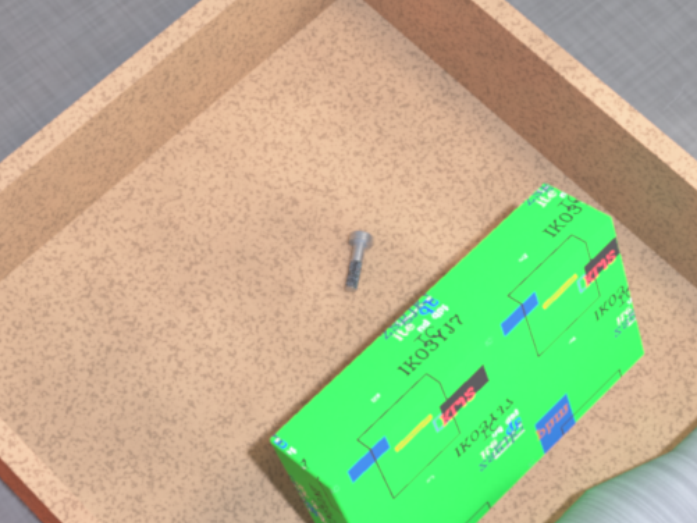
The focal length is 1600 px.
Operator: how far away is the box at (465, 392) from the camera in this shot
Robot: Measured from the camera, the box at (465, 392) is 63.6 centimeters away.
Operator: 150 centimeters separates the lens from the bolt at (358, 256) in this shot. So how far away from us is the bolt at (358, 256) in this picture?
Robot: The depth of the bolt at (358, 256) is 150 centimeters.
